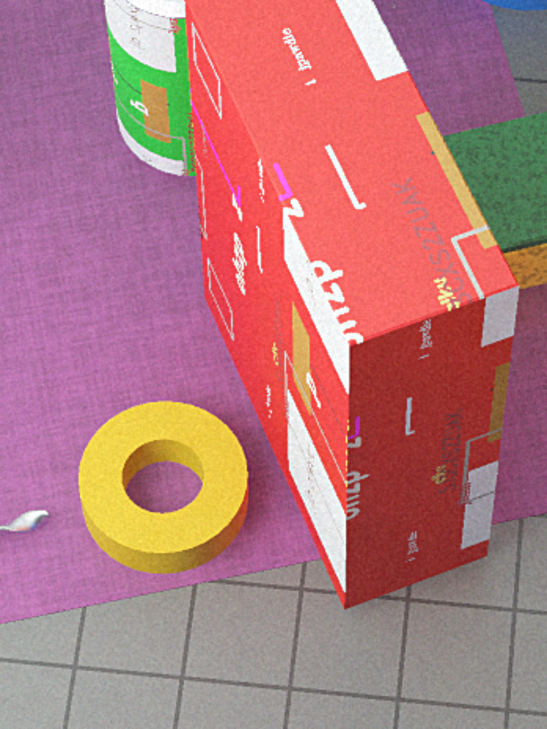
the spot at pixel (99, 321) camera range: 115.5 cm
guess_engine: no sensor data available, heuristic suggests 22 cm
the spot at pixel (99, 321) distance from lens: 115.5 cm
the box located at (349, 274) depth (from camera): 92.2 cm
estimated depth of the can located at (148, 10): 108.5 cm
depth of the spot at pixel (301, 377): 101.2 cm
